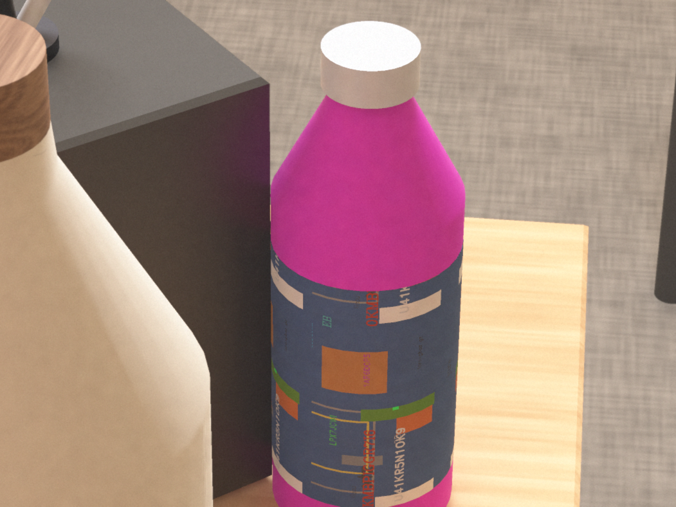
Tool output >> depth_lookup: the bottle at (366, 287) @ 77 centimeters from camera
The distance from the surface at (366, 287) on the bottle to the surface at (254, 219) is 5 centimeters.
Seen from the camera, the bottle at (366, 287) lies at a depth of 77 centimeters.
